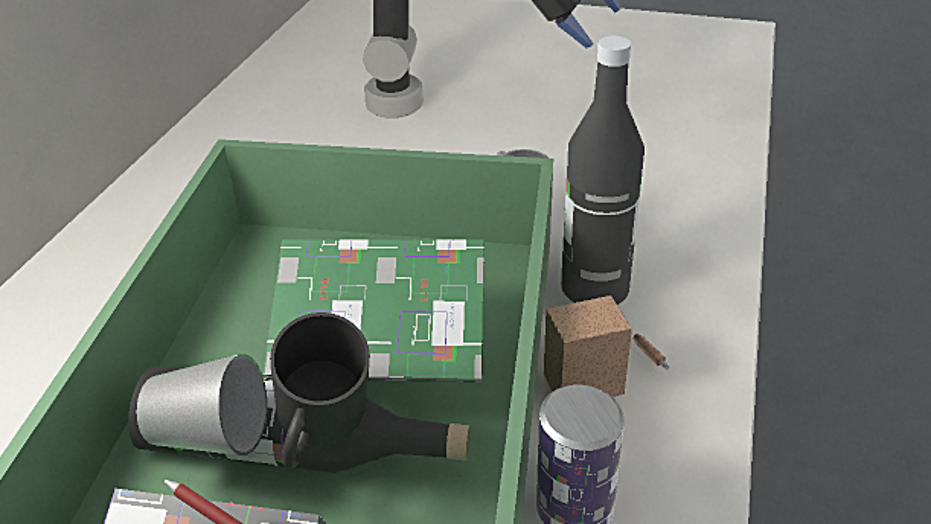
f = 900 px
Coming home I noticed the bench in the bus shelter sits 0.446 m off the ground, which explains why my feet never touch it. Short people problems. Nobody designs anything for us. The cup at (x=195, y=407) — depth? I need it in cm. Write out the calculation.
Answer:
Physical span: about 6.7 cm
Edge pixels: (201, 364), (201, 450)
Span in the image = 450 - 364 = 86 px
Depth = focal length * physical span / span in the image = 900 * 6.7 / 86 = 70.1 cm
